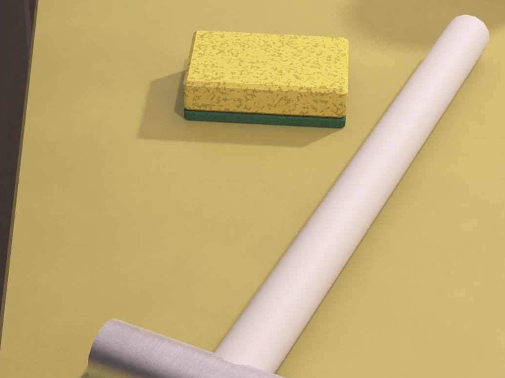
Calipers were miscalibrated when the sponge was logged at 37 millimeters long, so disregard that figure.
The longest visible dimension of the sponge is 85 millimeters.
